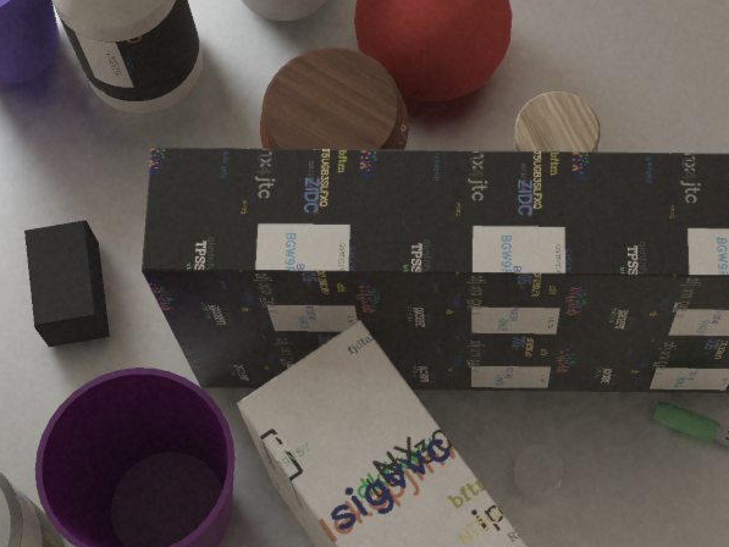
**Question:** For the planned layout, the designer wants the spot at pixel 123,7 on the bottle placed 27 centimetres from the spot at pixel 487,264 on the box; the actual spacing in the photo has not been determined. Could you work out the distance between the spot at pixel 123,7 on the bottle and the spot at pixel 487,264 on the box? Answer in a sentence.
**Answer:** My estimate is 24.5 centimetres.

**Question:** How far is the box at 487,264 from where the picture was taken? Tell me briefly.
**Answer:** Depth: 73.5 centimetres.

